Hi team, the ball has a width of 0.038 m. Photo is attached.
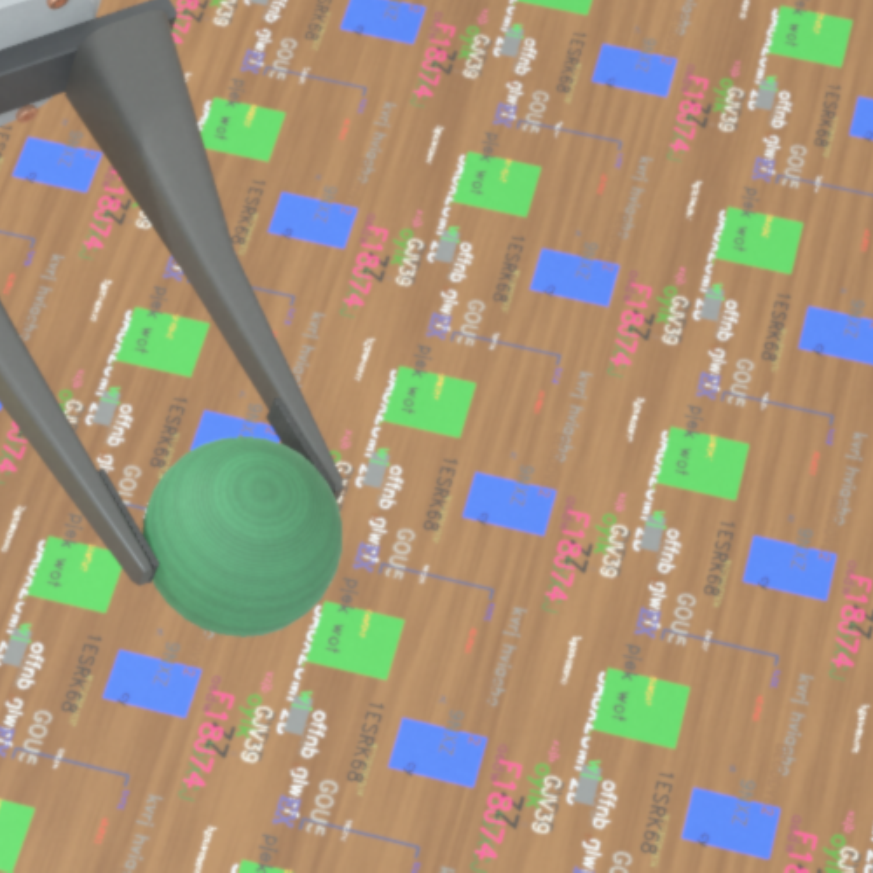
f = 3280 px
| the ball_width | 0.038 m |
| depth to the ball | 0.628 m |
